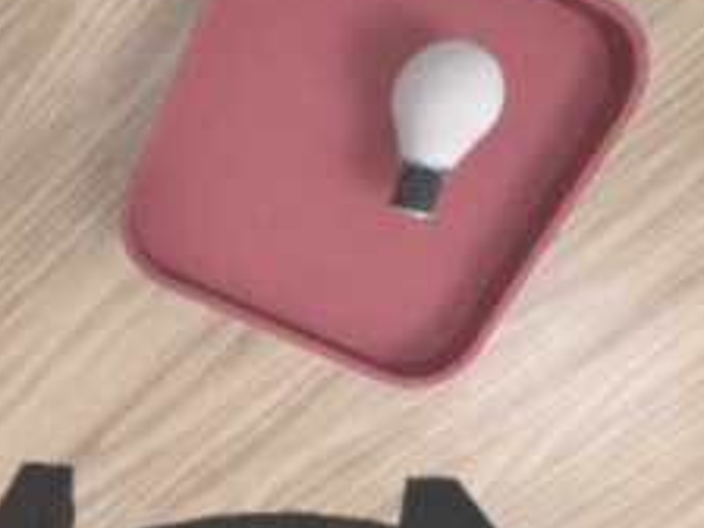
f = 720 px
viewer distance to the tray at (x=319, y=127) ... 7.3 in
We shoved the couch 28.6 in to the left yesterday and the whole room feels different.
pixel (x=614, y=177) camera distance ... 8.2 in
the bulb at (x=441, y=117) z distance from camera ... 6.7 in
